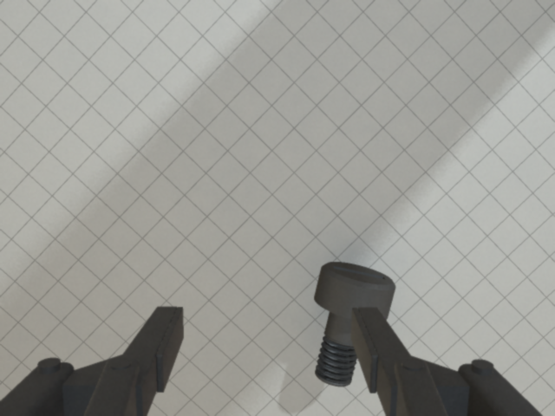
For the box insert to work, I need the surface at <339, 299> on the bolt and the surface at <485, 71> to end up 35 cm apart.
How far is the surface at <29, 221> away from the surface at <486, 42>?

20.2 cm.

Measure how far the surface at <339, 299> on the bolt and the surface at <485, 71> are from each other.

11 cm.

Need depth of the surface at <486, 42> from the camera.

21.3 cm.

